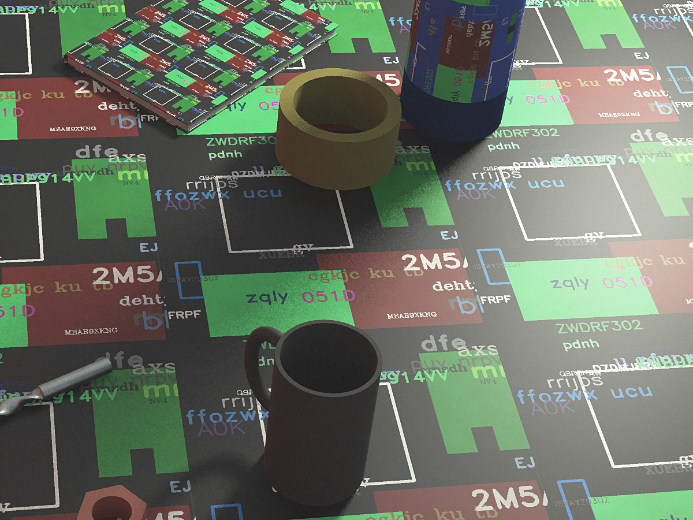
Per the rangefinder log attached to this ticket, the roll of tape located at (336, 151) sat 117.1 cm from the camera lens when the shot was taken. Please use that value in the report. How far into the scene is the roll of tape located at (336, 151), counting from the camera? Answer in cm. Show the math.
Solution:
Depth = 117.1 cm, as given
So the depth is 117.1 cm.
